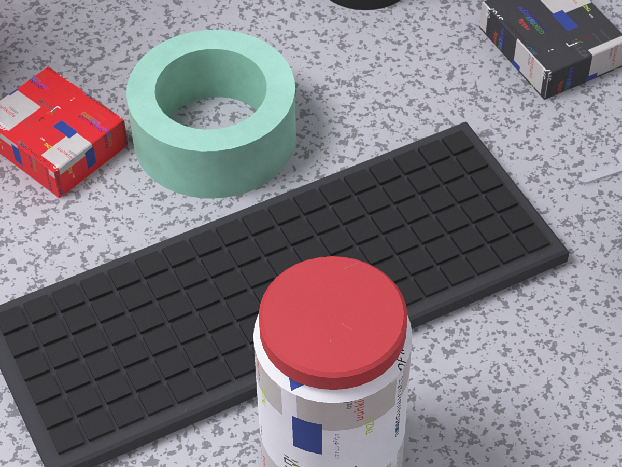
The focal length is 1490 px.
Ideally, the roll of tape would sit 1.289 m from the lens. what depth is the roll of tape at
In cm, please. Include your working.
Actual span ≈ 11.1 cm
Endpoints: (129, 116), (295, 111)
Apparent span = √((295 − 129)² + (116 − 111)²) = 166 px
Distance from the camera = focal length × actual span ÷ apparent span = 1490 × 11.1 ÷ 166 = 99.6 cm
